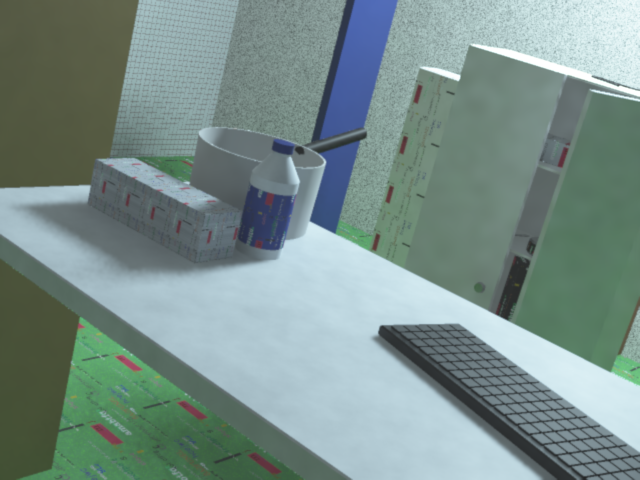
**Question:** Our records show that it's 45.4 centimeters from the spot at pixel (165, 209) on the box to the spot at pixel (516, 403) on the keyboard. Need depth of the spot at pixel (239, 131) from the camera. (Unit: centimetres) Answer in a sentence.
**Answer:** The distance between the lens and the spot at pixel (239, 131) is 131.6 centimeters.

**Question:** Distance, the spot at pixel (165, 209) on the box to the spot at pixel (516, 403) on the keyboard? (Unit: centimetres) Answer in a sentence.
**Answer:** Measured in 3D, the distance from the spot at pixel (165, 209) on the box to the spot at pixel (516, 403) on the keyboard is 45.4 centimeters.

